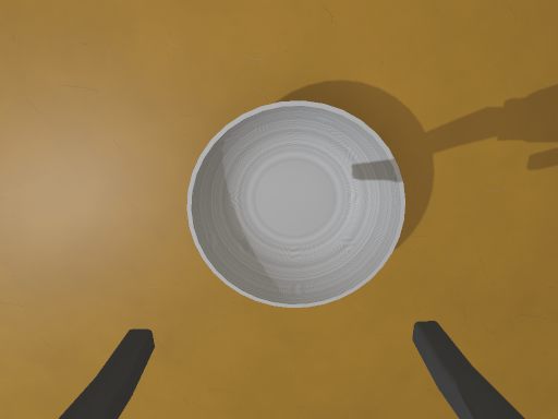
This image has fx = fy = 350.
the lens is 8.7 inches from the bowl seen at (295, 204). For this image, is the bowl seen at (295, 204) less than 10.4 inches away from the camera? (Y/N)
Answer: Y.
